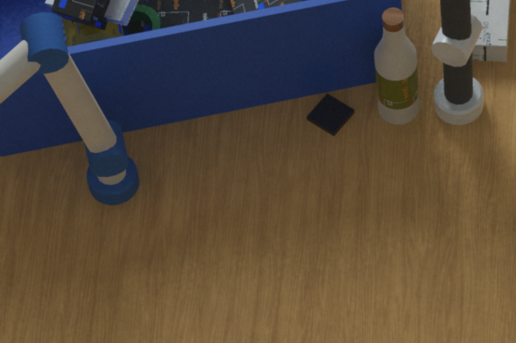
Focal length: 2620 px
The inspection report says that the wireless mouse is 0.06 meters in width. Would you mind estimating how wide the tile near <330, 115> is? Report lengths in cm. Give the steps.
Depth ≈ 380.3 cm
Endpoints: (316, 106), (345, 123)
Span in the image = √((345 − 316)² + (123 − 106)²) = 34 px
Actual span = depth × span in the image / focal length = 380.3 × 34 / 2620 = 4.9 cm
